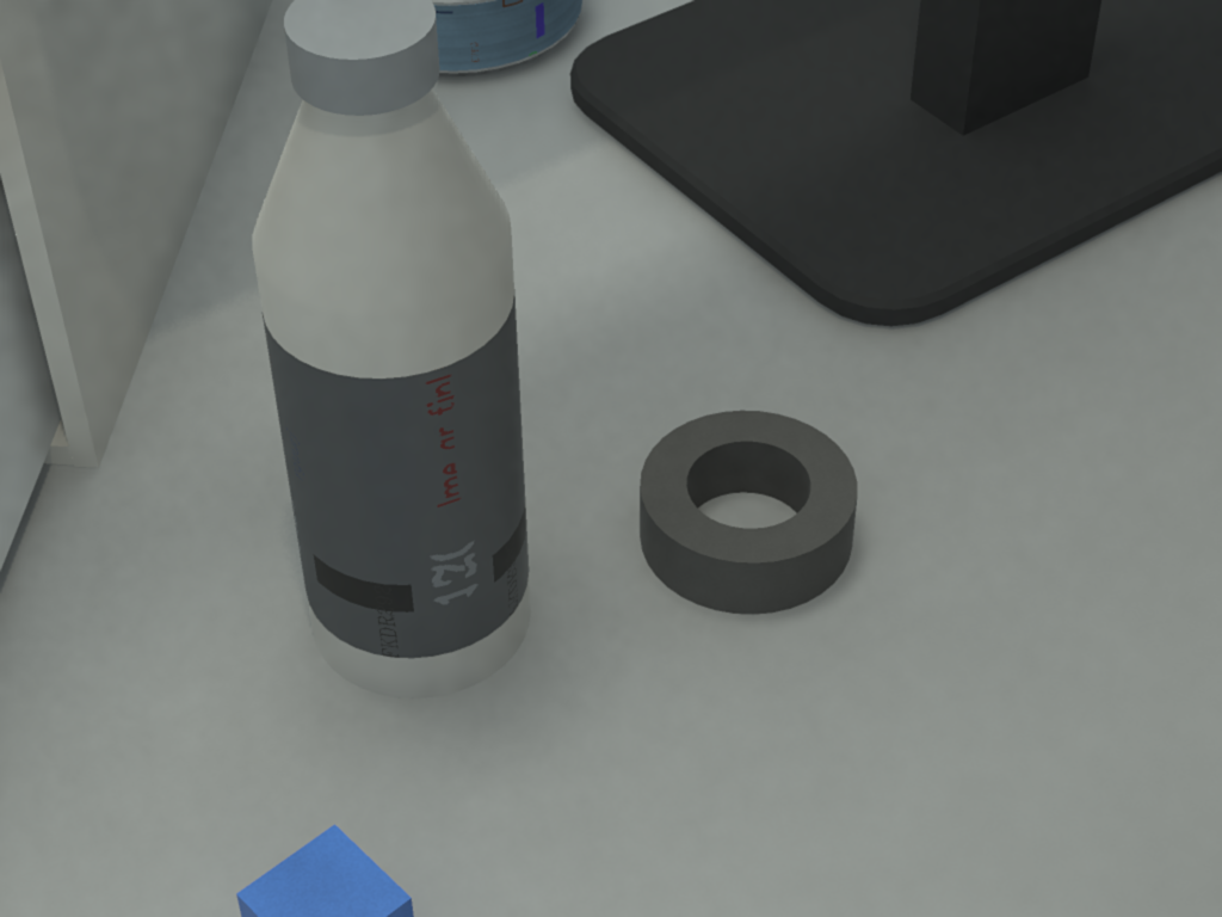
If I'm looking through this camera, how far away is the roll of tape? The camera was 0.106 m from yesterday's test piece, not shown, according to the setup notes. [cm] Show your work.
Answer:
Actual size: about 5.4 cm
Edges: (640, 512), (855, 512)
Size in pixels = 855 - 640 = 215 px
Focal length: about 2150 px
Distance from the camera = focal length * actual size / size in pixels = 2150 * 5.4 / 215 = 54.0 cm
